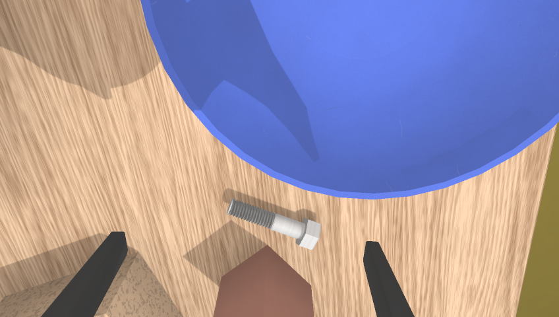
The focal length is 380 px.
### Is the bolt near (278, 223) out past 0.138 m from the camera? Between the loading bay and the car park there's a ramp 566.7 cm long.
yes

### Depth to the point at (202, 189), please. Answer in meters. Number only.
0.217

